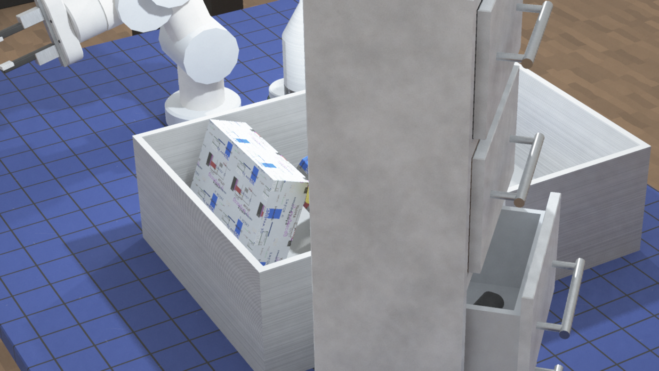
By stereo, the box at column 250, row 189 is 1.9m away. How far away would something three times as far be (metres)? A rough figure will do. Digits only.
5.7

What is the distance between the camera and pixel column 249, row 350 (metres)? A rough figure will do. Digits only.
1.8

